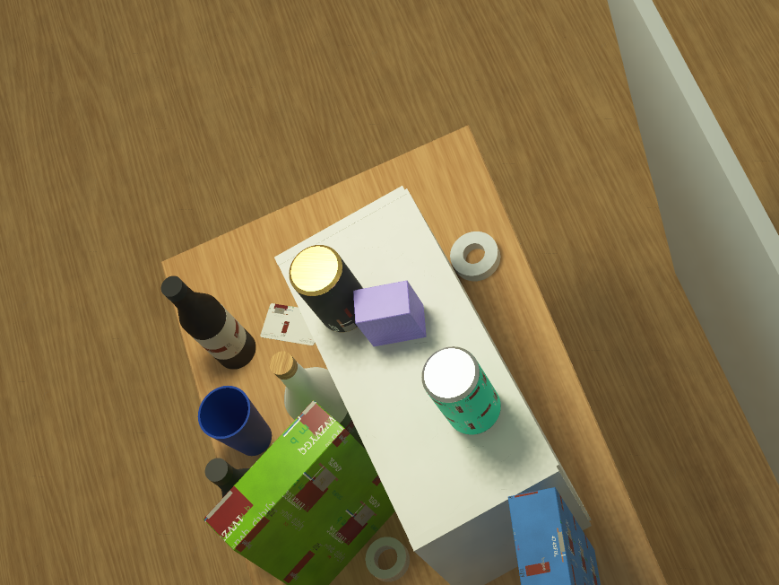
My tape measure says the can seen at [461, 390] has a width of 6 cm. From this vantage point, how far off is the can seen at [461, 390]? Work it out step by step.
Actual size = 6.0 cm (from the question)
Edges: (437, 406), (485, 375)
Apparent size = sqrt((485 - 437)^2 + (406 - 375)^2) = 57 px
Focal length: about 1430 px
Depth = focal length * actual size / apparent size = 1430 * 6.0 / 57 = 150.5 cm
